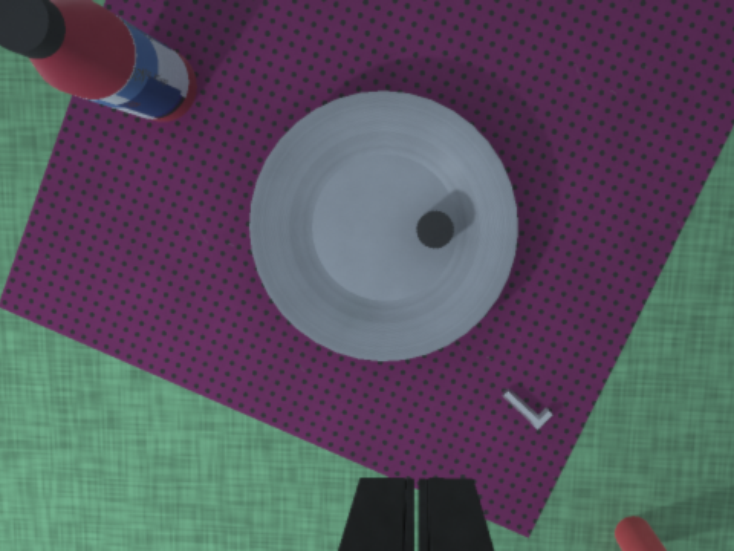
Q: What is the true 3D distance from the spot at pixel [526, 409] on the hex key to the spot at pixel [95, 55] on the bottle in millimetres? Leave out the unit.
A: 355
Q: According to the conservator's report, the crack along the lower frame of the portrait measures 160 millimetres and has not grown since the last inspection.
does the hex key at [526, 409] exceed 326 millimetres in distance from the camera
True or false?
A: true
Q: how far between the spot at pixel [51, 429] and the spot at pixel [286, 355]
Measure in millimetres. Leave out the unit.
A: 197
